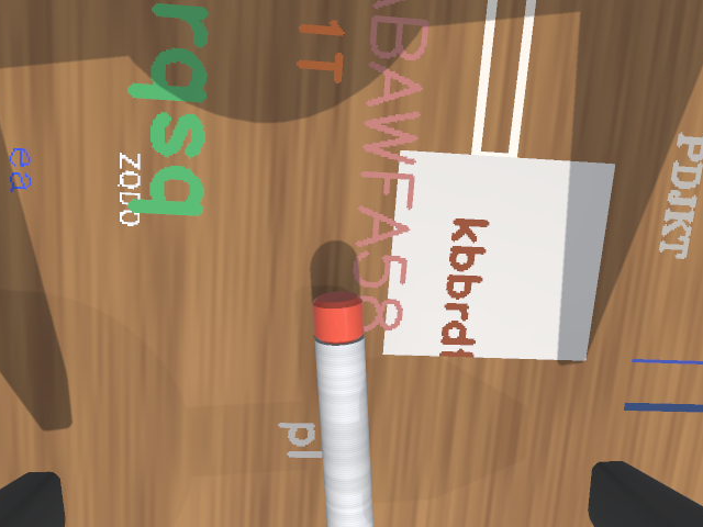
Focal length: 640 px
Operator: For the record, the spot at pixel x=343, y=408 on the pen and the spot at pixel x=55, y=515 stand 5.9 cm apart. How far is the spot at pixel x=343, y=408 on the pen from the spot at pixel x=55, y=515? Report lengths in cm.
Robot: Straight-line distance, the spot at pixel x=343, y=408 on the pen to the spot at pixel x=55, y=515: 5.9 cm.
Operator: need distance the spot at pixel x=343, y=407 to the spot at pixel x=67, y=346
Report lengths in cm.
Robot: Going straight from the spot at pixel x=343, y=407 to the spot at pixel x=67, y=346 covers 5.9 cm.
